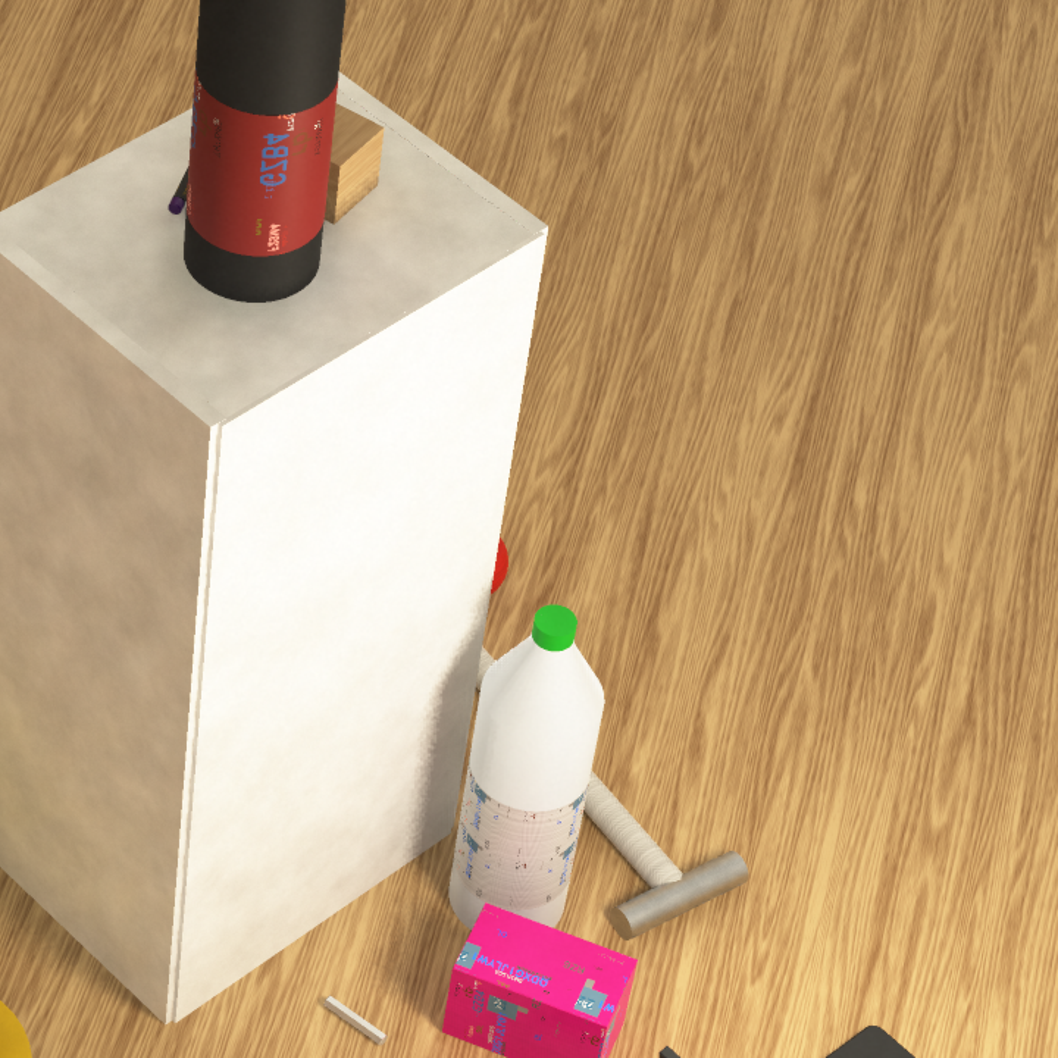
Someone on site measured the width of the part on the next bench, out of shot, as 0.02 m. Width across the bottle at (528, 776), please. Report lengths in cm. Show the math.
Depth ~ 274.0 cm
Opposite edges: (469, 759), (587, 779)
Apparent size = sqrt((587 - 469)**2 + (779 - 759)**2) = 120 px
Focal length ~ 3820 px
True size = depth * apparent size / focal length = 274.0 * 120 / 3820 = 8.6 cm
